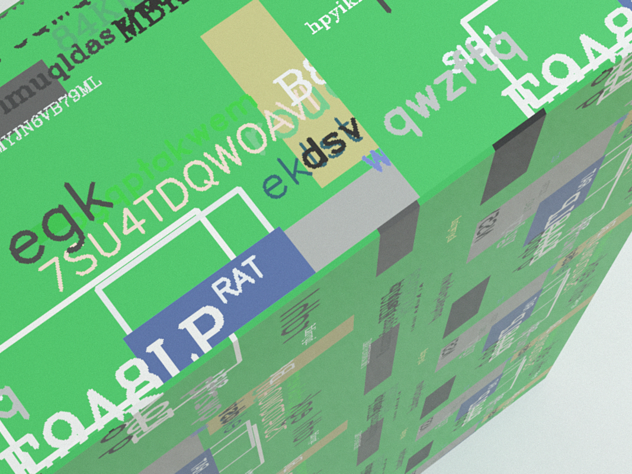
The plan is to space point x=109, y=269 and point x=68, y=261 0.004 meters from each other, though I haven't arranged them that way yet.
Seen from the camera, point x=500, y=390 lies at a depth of 0.458 meters.
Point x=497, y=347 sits 0.378 meters from the camera.
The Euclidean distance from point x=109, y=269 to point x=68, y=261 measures 0.006 meters.
